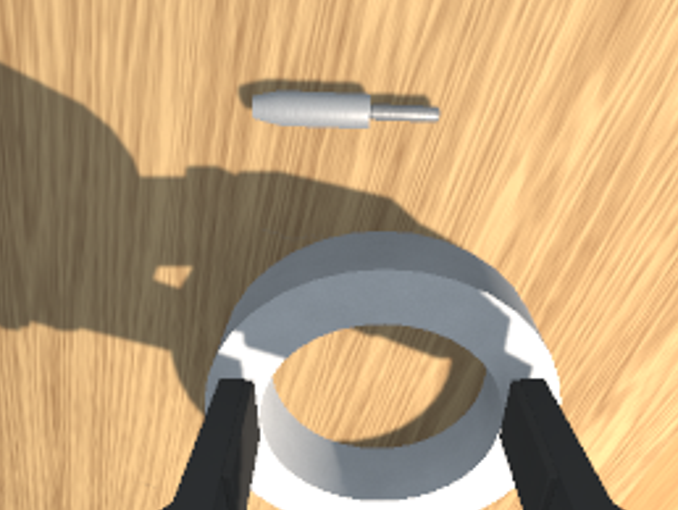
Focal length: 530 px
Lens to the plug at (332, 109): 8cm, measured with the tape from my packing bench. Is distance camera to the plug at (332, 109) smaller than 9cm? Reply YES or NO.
YES
